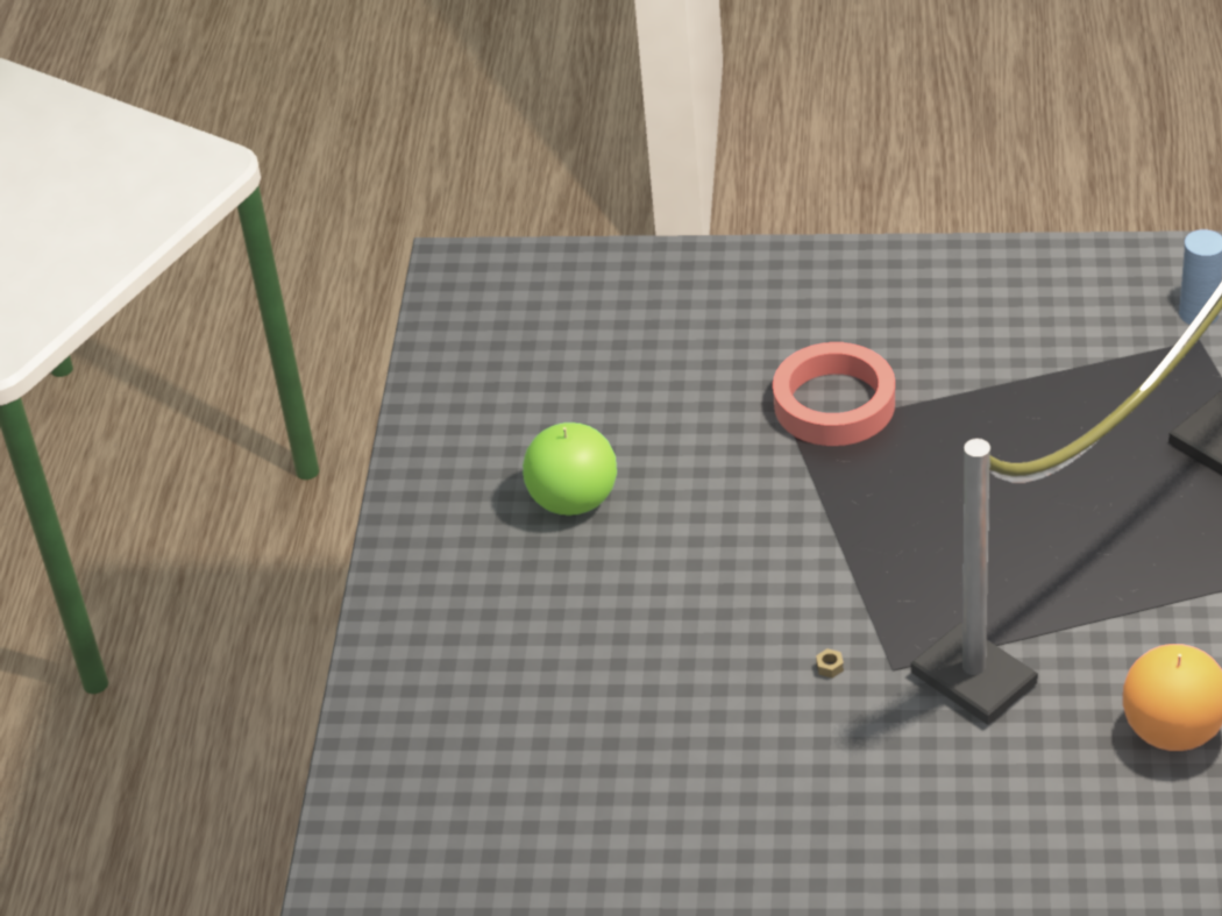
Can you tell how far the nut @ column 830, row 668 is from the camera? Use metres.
2.15 meters

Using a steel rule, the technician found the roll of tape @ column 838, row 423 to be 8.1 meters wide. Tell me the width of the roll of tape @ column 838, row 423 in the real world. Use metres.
It looks closer to 0.1 meters, so I'd double-check that 8.1 meters.

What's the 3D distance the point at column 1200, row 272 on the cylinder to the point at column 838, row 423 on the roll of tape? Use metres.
0.34 meters

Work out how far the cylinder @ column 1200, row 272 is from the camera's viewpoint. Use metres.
2.4 meters

